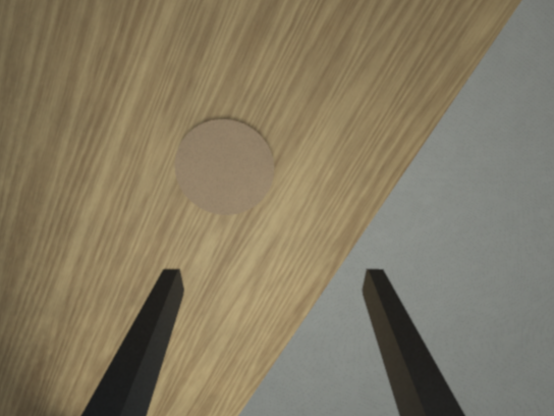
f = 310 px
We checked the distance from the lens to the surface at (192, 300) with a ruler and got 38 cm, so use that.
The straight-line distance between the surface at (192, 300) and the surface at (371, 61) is 33.2 cm.
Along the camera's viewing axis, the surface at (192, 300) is 38 cm out.
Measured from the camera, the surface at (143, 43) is 26.9 cm away.
